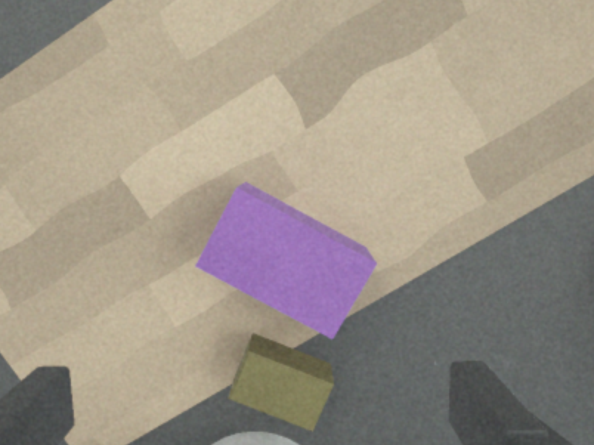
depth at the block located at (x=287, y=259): 21.4 cm.
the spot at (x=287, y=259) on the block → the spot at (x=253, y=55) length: 10.8 cm.
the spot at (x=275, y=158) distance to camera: 24.2 cm.
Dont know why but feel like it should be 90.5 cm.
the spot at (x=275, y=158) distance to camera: 24.2 cm.
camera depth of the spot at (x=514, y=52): 23.3 cm.
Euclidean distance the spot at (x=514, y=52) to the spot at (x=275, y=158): 13.4 cm.
